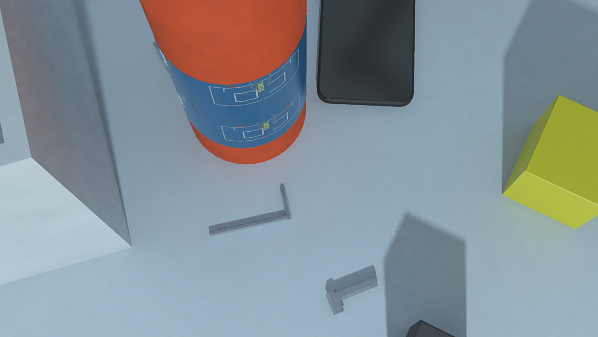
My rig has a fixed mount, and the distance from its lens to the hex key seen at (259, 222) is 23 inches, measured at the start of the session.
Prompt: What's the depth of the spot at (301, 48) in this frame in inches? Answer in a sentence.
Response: The camera is separated from the spot at (301, 48) by 18.5 inches.

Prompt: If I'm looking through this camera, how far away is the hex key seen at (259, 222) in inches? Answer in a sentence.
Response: The distance from the camera to the hex key seen at (259, 222) is 23 inches.

